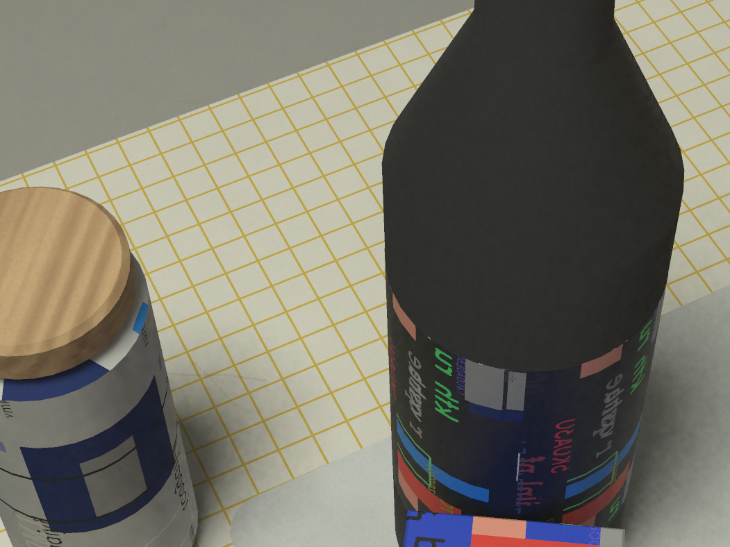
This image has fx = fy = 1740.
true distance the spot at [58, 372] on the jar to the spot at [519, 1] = 16.8 cm.
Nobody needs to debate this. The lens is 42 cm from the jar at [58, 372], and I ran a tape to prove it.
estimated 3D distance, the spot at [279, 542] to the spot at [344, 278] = 10.1 cm.
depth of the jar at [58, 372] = 42 cm.
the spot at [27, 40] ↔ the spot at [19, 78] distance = 5.4 cm.
